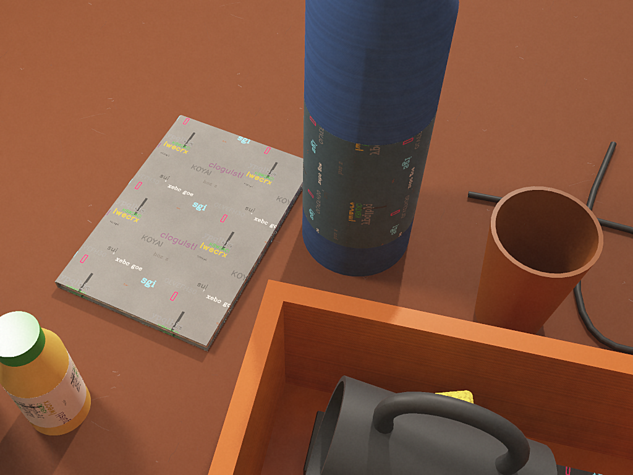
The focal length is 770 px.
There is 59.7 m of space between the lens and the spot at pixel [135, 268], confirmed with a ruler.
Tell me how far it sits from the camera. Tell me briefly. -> That 59.7 m doesn't fit this picture. I'd estimate 59.7cm.
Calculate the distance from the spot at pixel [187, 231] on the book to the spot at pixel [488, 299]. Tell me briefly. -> 24.1cm or so.
